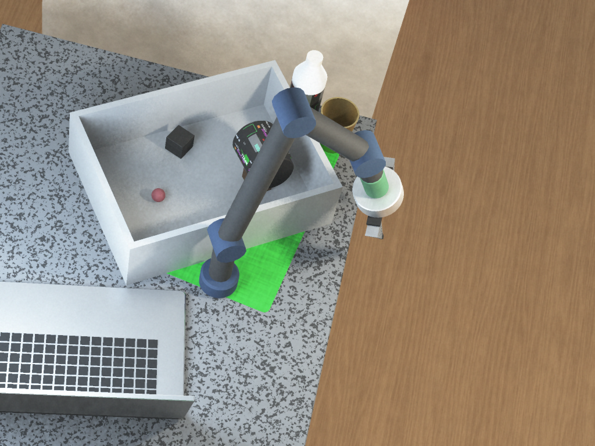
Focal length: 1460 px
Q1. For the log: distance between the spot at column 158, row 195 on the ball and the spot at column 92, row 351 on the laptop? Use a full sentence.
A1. Measured point to point, the spot at column 158, row 195 on the ball and the spot at column 92, row 351 on the laptop are 0.33 metres apart.

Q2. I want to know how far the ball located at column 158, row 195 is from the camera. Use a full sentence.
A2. The range from the camera to the ball located at column 158, row 195 is 2.63 metres.

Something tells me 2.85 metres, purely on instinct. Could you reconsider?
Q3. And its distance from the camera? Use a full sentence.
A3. The range from the camera to the ball located at column 158, row 195 is 2.63 metres.

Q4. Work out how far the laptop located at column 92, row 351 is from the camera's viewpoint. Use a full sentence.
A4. The laptop located at column 92, row 351 sits 2.46 metres from the camera.

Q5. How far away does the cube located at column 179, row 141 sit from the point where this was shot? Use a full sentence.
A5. The cube located at column 179, row 141 has a depth from the camera of 2.69 metres.

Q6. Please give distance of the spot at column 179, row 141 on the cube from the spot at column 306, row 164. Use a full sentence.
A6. The distance from the spot at column 179, row 141 on the cube to the spot at column 306, row 164 is 0.24 metres.

